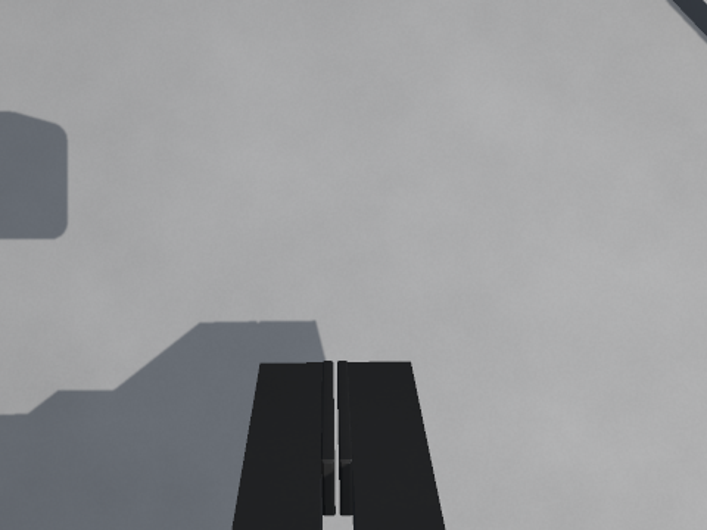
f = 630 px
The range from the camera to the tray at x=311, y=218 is 18.1 cm.
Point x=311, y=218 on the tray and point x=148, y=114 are 5.6 cm apart.
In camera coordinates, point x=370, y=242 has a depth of 18.1 cm.
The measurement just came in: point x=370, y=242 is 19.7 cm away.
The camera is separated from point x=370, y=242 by 19.7 cm.
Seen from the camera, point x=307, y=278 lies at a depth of 19.6 cm.
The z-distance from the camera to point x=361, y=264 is 19.7 cm.
